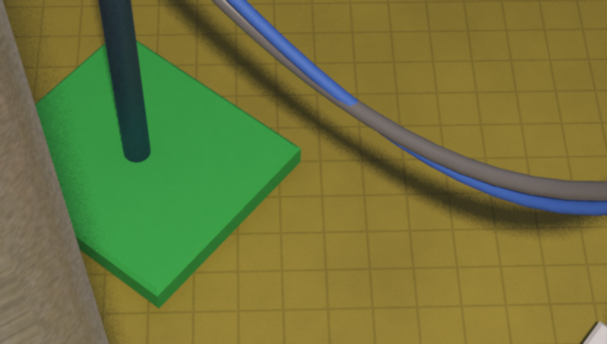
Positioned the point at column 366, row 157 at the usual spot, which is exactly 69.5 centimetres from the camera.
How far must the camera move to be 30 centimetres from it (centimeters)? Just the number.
39.5
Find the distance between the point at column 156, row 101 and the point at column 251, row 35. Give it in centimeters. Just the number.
18.8
